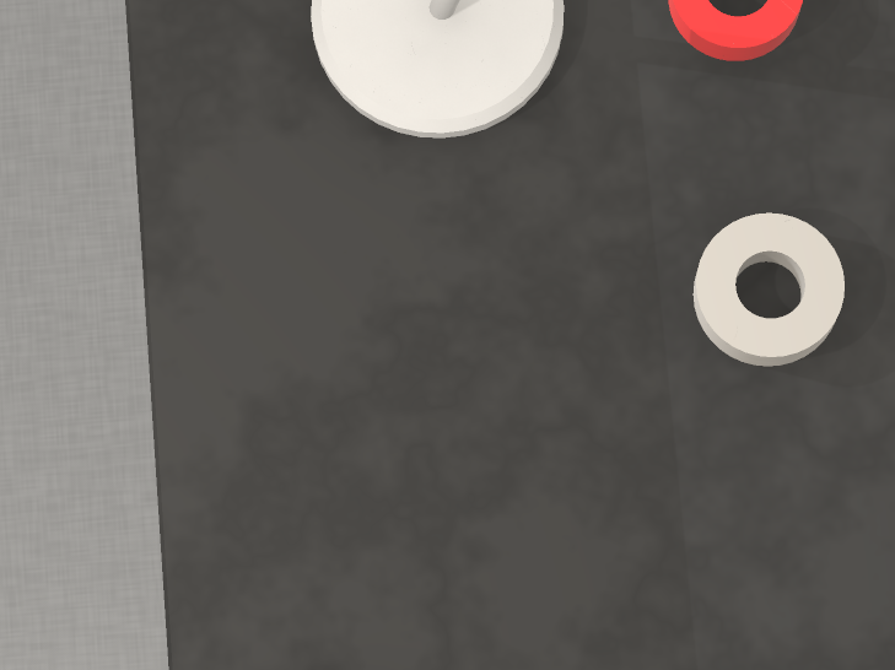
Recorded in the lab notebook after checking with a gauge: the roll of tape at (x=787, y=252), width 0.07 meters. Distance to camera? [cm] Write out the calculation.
Physical size ≈ 7.0 cm (your figure)
Endpoints: (703, 256), (833, 322)
Apparent size = √((833 − 703)² + (322 − 256)²) = 146 px
Focal length ≈ 3010 px
Depth = focal length × physical size ÷ apparent size = 3010 × 7.0 ÷ 146 = 144.3 cm
